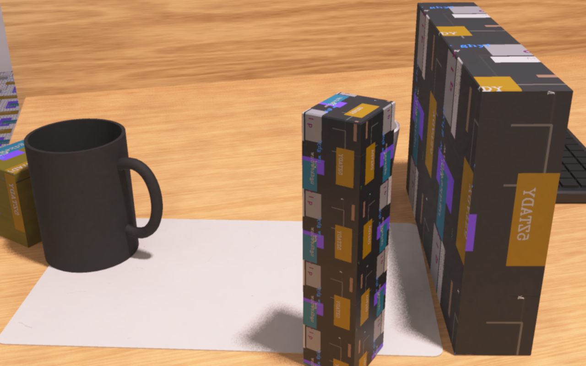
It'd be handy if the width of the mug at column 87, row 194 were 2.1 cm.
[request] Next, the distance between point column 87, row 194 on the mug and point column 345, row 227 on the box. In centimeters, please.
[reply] 25.1 centimeters
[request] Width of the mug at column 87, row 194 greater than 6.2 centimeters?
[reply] Yes
